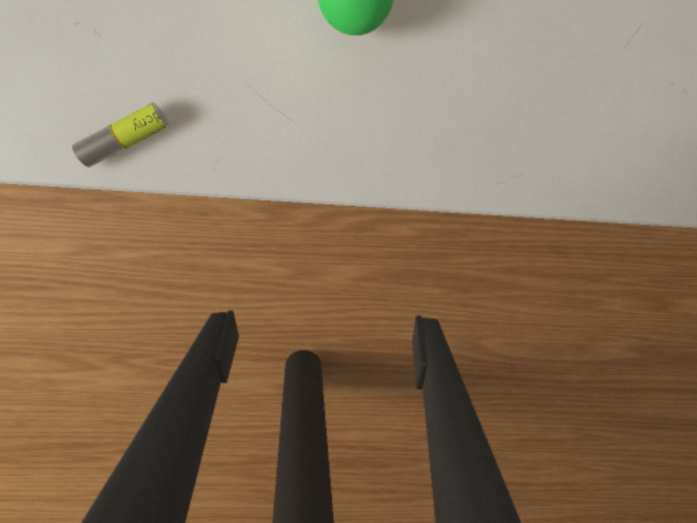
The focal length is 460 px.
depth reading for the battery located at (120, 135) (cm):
24.7
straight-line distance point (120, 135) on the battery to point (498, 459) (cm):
131.3
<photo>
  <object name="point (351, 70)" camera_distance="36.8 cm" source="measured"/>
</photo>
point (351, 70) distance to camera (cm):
36.8
